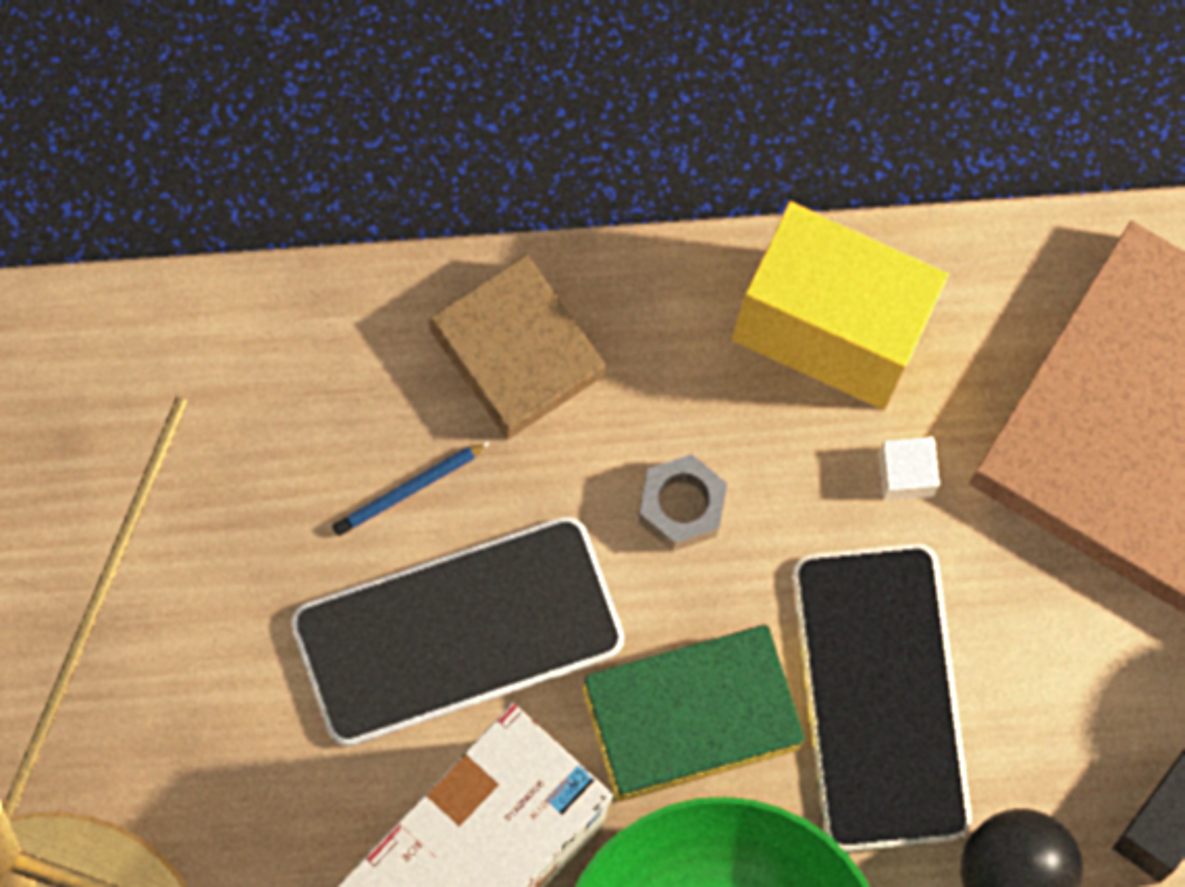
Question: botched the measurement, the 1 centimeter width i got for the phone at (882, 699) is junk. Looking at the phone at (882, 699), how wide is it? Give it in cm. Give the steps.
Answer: Distance from the camera ≈ 222.1 cm
Edges: (810, 706), (952, 689)
Apparent span = √((952 - 810)² + (706 - 689)²) = 143 px
Focal length ≈ 4690 px
Physical span = distance from the camera · apparent span / focal length = 222.1 · 143 / 4690 = 6.8 cm
